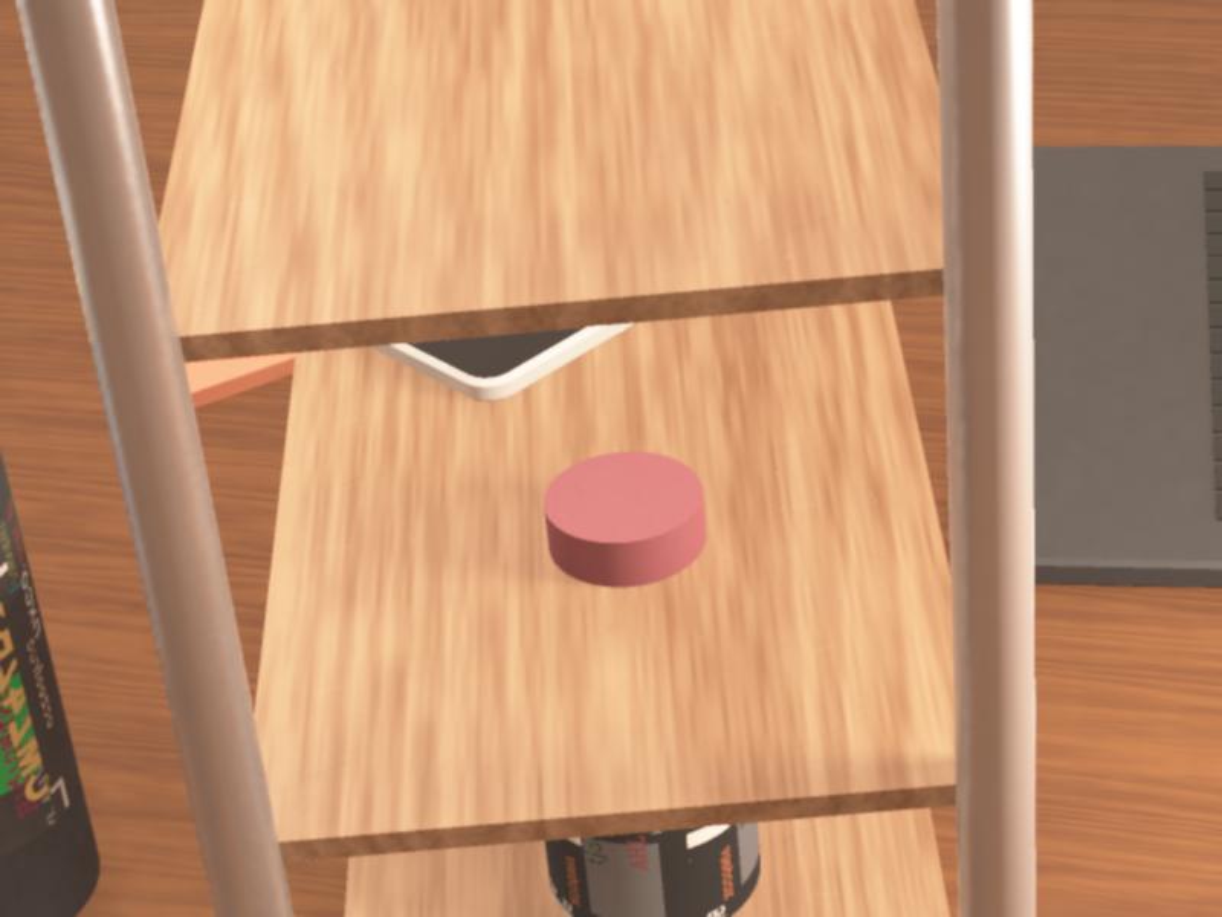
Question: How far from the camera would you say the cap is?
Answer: ~805 mm

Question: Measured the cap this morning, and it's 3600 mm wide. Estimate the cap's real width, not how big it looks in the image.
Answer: It looks closer to 44 mm, so I'd double-check that 3600 mm.

